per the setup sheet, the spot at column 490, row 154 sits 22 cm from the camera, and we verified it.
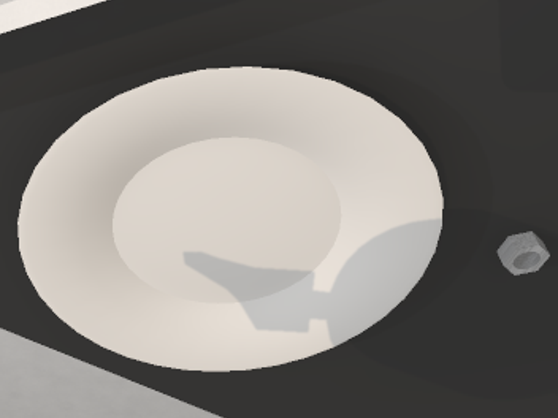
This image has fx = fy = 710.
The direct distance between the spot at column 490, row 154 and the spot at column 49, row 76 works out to 12.8 cm.
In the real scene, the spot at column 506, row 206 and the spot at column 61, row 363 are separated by 126.3 cm, point to point.
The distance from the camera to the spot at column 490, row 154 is 22 cm.
